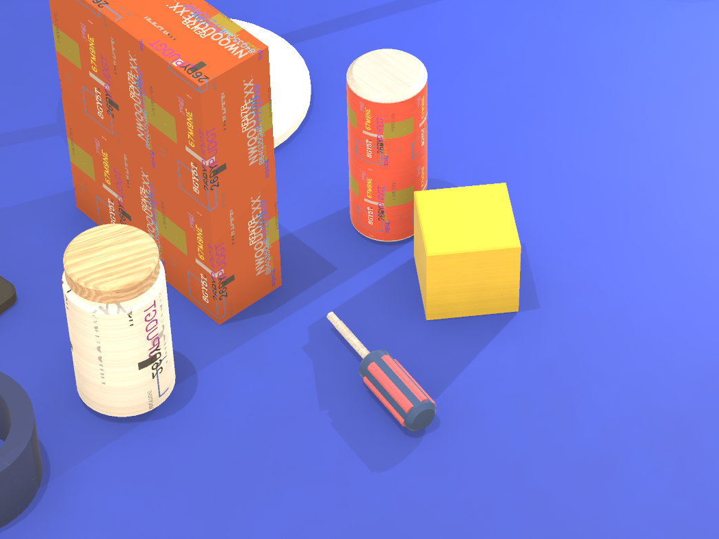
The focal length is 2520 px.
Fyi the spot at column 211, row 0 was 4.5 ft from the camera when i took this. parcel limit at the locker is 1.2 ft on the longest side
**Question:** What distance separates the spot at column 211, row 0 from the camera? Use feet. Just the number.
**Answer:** 4.5

